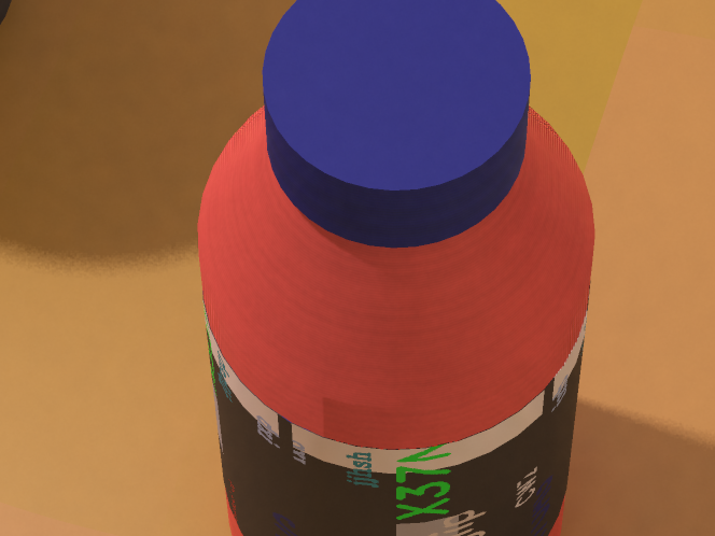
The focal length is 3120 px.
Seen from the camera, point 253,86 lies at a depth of 484 mm.
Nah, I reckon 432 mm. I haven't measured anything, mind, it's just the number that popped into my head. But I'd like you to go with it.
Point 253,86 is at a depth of 484 mm.
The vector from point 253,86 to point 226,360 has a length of 108 mm.
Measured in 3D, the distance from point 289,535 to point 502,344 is 58 mm.
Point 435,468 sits 384 mm from the camera.
